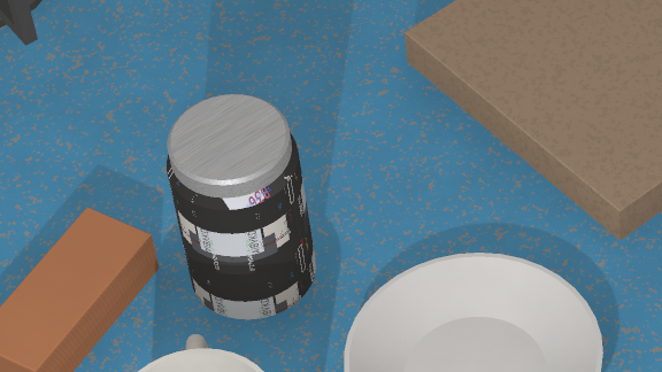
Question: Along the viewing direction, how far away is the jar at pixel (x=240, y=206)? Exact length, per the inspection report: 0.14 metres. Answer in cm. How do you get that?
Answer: Physical size ≈ 14.0 cm (as stated)
Edge pixels: (218, 97), (266, 315)
Size in pixels = √((266 − 218)² + (315 − 97)²) = 223 px
Focal length ≈ 2540 px
Distance from the camera = focal length × physical size / size in pixels = 2540 × 14.0 / 223 = 159.5 cm
